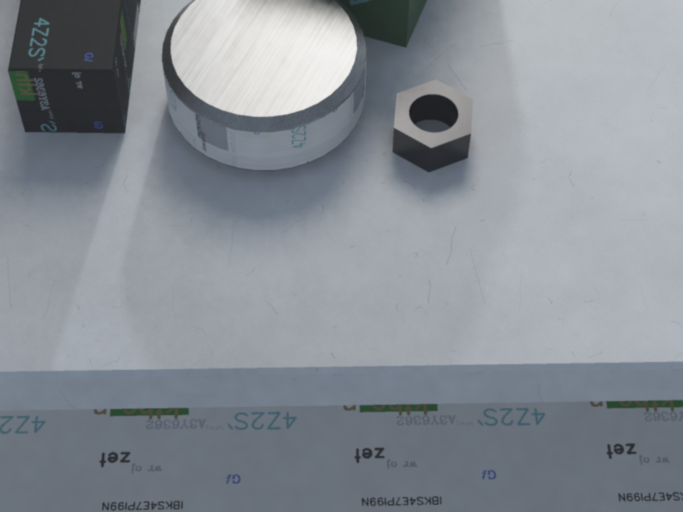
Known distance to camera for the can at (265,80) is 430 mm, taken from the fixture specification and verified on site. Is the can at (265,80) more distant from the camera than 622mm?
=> no
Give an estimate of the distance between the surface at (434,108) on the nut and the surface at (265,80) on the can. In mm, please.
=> about 56mm
